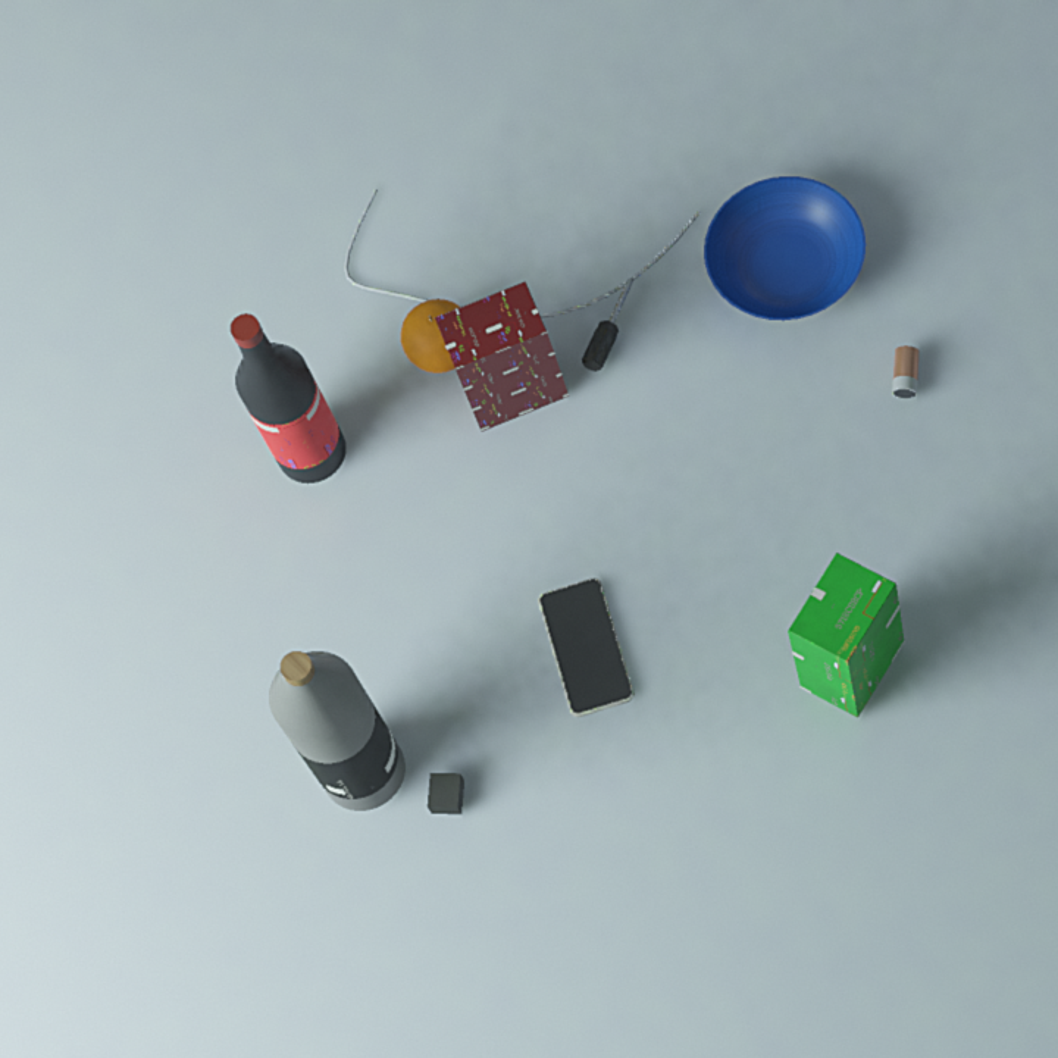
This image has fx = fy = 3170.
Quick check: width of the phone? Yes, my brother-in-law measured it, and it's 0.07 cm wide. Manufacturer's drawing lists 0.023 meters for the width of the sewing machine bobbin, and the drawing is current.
Roughly 0.07 meters. The 0.07 cm figure must have the wrong number or unit.
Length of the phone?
about 0.14 meters
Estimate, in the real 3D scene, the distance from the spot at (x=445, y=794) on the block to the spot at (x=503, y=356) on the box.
about 0.45 meters
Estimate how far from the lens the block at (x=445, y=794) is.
about 3.2 meters
